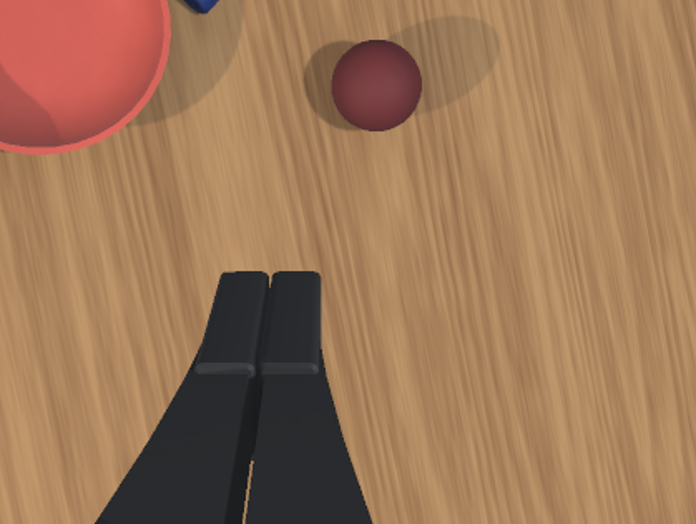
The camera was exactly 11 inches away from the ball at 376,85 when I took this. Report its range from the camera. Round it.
11 inches
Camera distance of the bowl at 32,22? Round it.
About 11 inches
